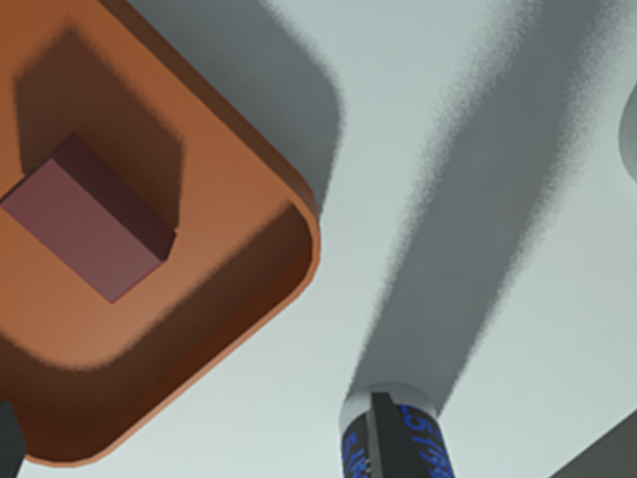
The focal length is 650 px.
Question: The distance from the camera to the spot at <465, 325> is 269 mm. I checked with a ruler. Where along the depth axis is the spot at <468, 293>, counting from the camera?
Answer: about 263 mm

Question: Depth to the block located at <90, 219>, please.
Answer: about 213 mm

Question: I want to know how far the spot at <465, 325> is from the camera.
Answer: 269 mm

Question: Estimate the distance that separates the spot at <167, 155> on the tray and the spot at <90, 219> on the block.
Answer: about 36 mm

